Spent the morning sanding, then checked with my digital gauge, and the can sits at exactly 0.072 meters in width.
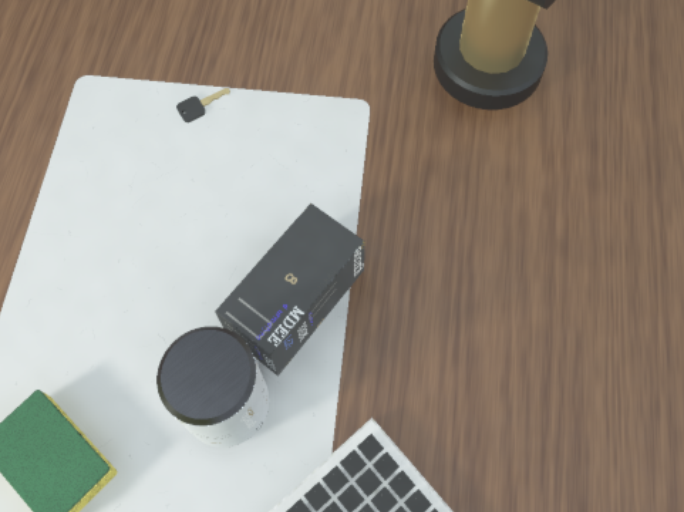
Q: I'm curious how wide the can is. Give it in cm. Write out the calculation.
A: Real size: about 7.2 cm (given)
No estimate is needed, so the answer is 7.2 cm.
